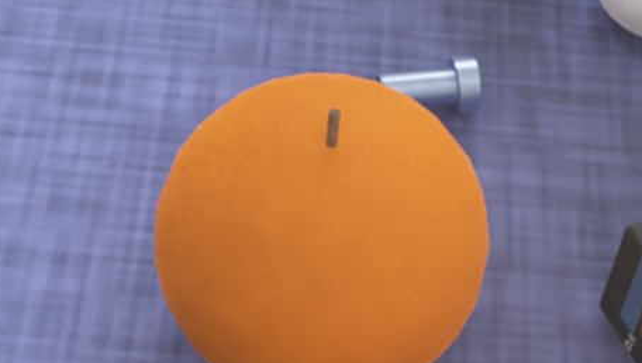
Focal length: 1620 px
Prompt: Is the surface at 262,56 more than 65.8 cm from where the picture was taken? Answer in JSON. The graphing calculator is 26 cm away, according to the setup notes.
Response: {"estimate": false}

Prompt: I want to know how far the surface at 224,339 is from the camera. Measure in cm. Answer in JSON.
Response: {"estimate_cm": 34.6}

